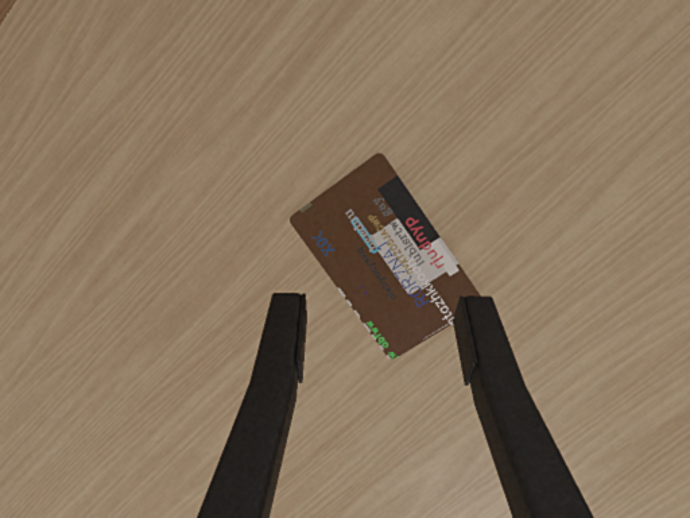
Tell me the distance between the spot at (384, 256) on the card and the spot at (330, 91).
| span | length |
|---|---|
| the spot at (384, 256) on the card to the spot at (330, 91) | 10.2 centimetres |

10.2 centimetres

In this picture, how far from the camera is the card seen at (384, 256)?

roughly 29 centimetres

